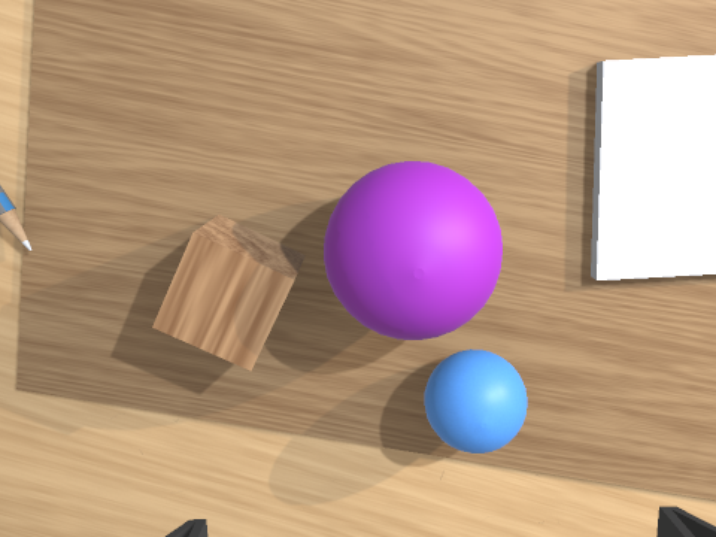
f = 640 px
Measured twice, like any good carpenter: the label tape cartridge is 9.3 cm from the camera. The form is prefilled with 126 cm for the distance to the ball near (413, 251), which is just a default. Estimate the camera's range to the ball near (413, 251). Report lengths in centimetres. 20.5 cm
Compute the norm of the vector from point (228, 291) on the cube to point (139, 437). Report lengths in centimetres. 10.9 cm
